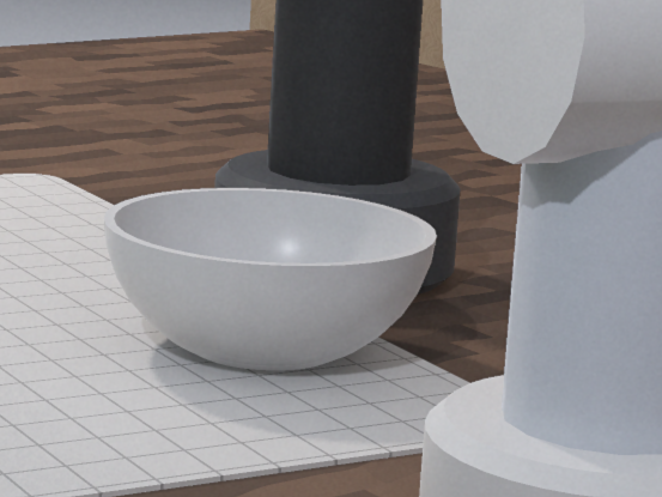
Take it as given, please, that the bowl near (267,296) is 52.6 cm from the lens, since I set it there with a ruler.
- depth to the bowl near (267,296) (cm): 52.6
